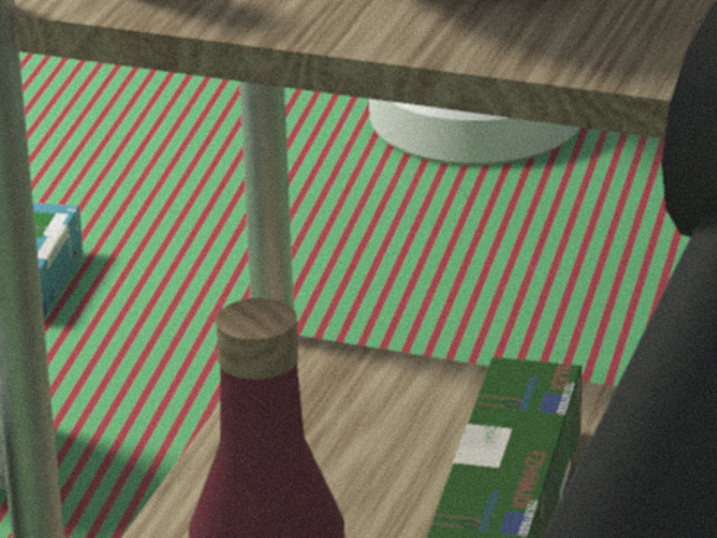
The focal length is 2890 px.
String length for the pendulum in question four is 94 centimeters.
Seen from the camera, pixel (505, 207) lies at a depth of 161.6 centimeters.
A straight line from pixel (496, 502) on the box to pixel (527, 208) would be 37.3 centimeters long.
